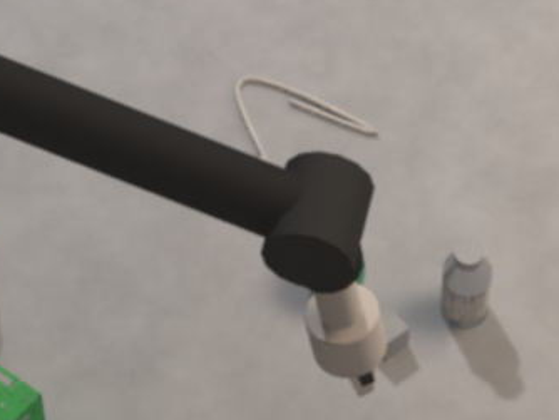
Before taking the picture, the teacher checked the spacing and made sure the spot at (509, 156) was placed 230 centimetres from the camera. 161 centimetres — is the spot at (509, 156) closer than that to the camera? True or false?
False.
